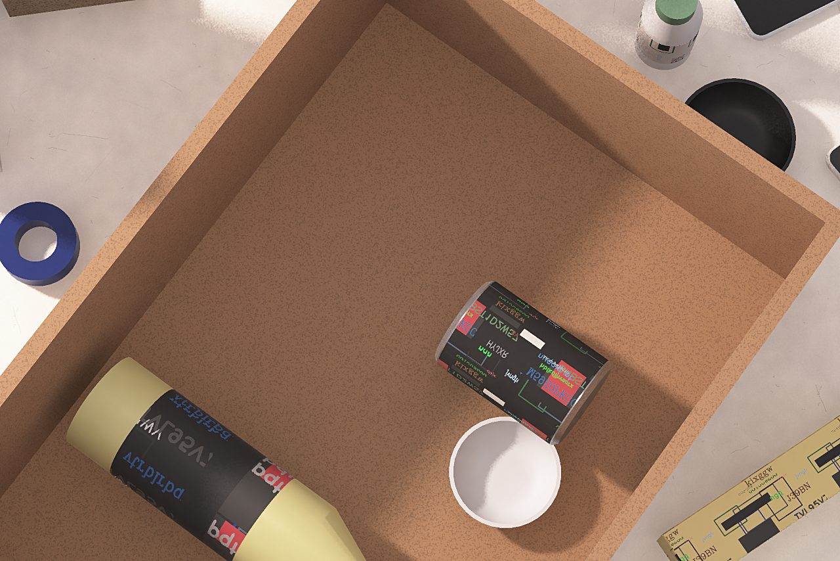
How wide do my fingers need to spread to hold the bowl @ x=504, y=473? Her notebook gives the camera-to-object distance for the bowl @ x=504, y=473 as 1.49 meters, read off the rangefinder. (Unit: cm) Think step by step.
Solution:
Distance = 149.0 cm (your figure)
Endpoints: (457, 444), (549, 505)
Size in the image = √((549 − 457)² + (505 − 444)²) = 110 px
Focal length ≈ 2230 px
Real size = distance × size in the image ÷ focal length = 149.0 × 110 ÷ 2230 = 7.3 cm
